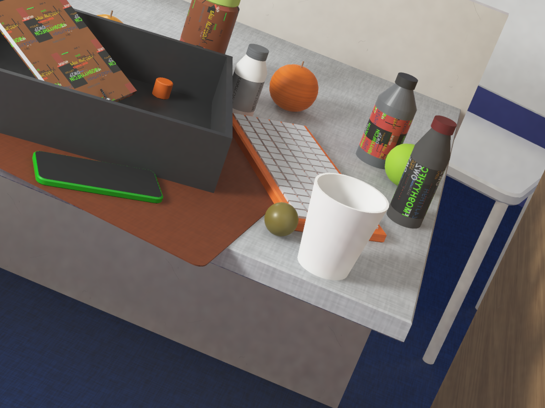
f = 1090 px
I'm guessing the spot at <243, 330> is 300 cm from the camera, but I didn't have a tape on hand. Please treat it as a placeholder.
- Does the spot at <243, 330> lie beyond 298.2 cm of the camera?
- No
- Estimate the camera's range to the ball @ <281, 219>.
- About 125.2 cm
